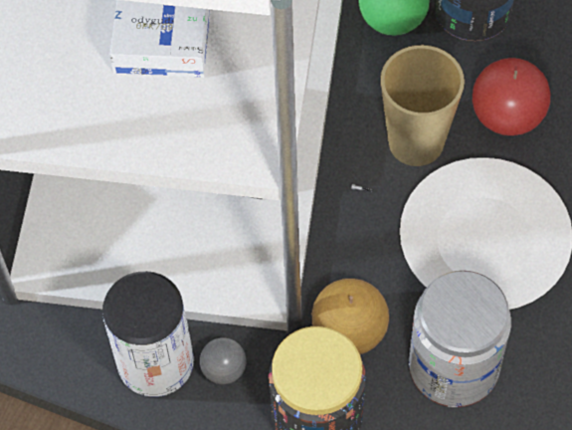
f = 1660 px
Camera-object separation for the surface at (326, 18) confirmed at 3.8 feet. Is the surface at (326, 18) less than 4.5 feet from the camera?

yes

